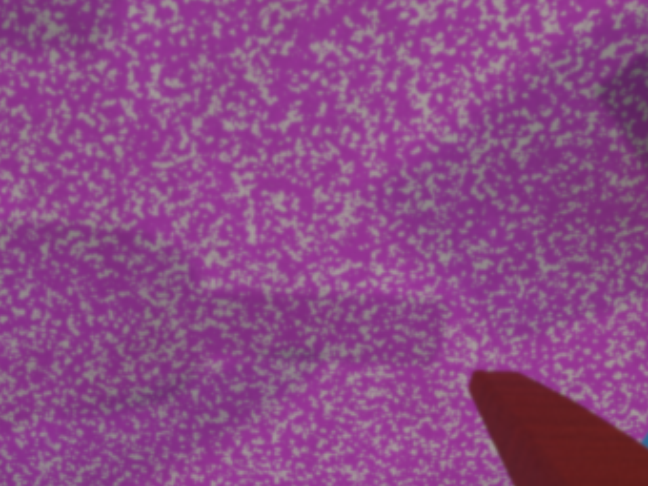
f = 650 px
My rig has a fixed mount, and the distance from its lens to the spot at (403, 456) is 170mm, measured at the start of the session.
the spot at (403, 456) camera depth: 170mm
